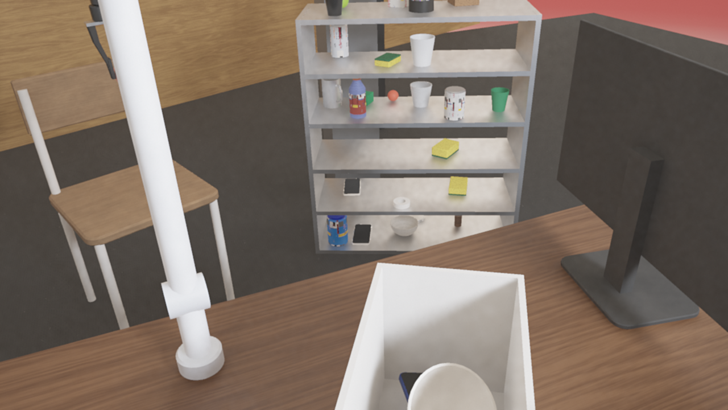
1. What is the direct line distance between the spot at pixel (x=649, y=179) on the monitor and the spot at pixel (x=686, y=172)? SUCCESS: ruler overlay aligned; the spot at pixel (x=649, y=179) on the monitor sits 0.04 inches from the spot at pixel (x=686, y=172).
I think there's been a mix-up: it looks like 2.5 inches, not 0.04 inches.
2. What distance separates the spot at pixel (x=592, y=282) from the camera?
43.1 inches.
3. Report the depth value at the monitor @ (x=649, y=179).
37.3 inches.
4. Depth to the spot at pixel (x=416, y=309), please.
32.6 inches.
